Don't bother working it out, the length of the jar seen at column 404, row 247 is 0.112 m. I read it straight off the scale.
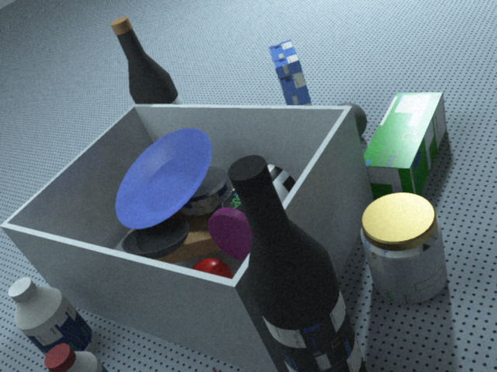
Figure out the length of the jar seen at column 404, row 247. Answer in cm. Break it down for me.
Physical size = 11.2 cm (from the question)
Answer: 11.2 cm
